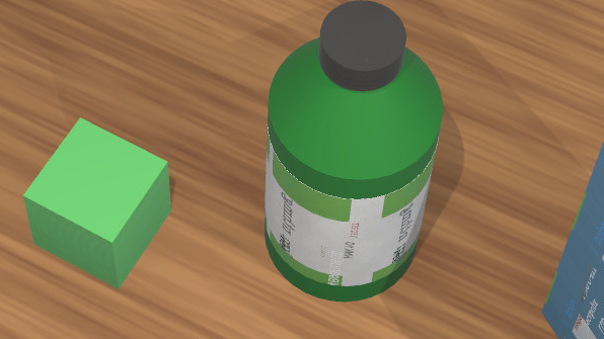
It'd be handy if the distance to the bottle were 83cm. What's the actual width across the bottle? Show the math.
Depth ≈ 60.6 cm
Edge pixels: (267, 147), (435, 154)
Size in pixels = √((435 - 267)² + (154 - 147)²) = 168 px
Focal length ≈ 1630 px
Real size = depth · size in pixels / focal length = 60.6 · 168 / 1630 = 6.2 cm
